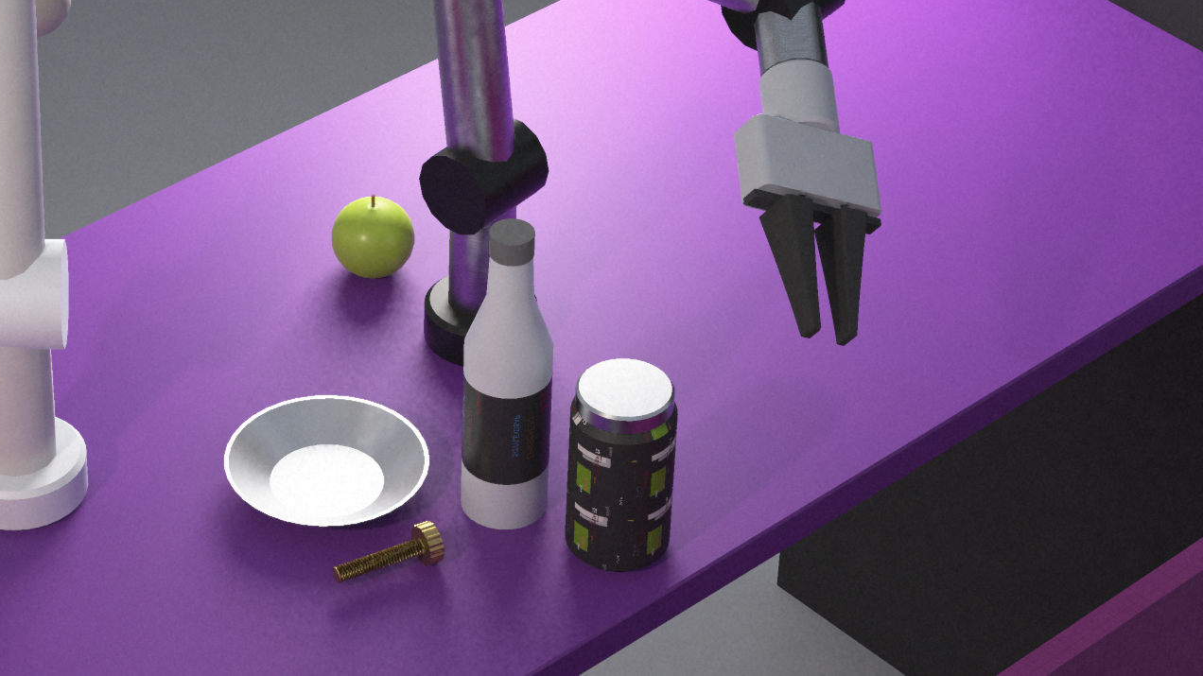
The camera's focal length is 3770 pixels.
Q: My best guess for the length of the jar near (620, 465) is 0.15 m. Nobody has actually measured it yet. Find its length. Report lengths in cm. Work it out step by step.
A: Depth ≈ 253.1 cm
Edge pixels: (614, 571), (627, 359)
Span in pixels = √((627 - 614)² + (571 - 359)²) = 212 px
Real span = depth · span in pixels / focal length = 253.1 · 212 / 3770 = 14.2 cm
